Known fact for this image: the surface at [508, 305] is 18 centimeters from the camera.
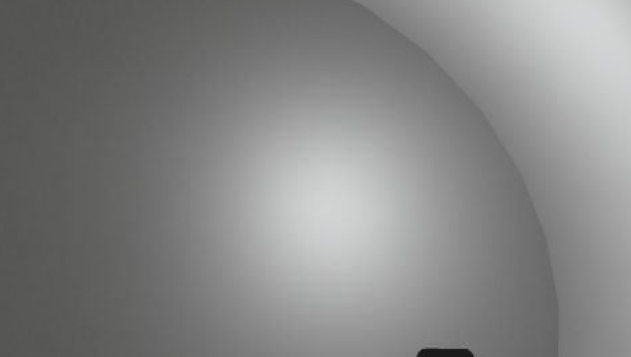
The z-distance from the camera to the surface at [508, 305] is 18 centimeters.
